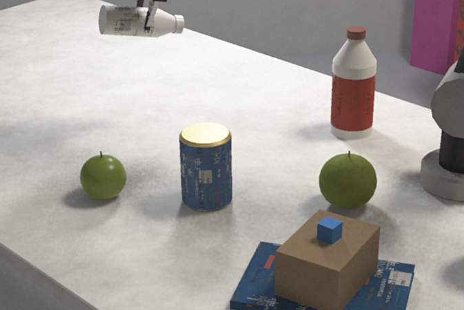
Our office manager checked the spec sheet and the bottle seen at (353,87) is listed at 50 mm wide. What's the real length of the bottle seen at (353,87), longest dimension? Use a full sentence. The span of the bottle seen at (353,87) along its longest direction is 137 mm.
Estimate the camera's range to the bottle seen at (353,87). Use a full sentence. The bottle seen at (353,87) sits 1107 mm from the camera.
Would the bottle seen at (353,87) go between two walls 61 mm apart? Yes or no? yes
